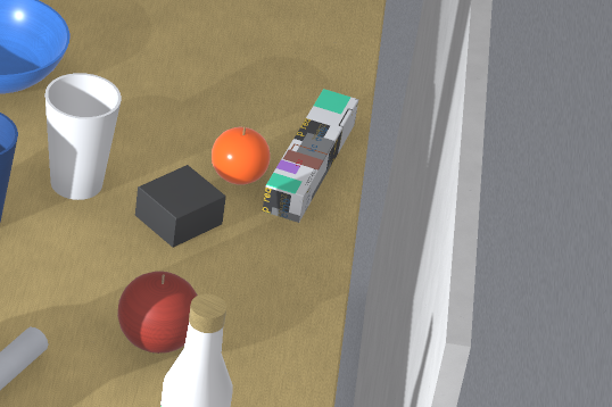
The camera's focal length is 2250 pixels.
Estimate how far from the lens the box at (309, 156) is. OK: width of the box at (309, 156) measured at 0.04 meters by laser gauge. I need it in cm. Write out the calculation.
Physical size = 4.0 cm (your figure)
Endpoints: (291, 144), (330, 166)
Size in the image = √((330 - 291)² + (166 - 144)²) = 45 px
Depth = focal length · physical size / size in the image = 2250 · 4.0 / 45 = 200.0 cm
